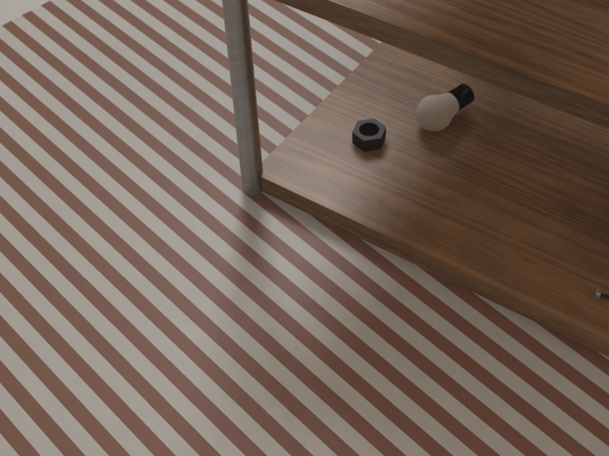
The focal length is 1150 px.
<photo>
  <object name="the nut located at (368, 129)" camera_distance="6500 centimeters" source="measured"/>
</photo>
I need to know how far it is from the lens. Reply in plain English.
It looks closer to 62.1 centimeters, so I'd double-check that 6500 centimeters.
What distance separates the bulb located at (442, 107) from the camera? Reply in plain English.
The bulb located at (442, 107) sits about 60.9 centimeters away.
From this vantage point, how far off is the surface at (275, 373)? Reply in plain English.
Approximately 53.4 centimeters.
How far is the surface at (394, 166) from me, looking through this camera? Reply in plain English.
It's 60.6 centimeters away.
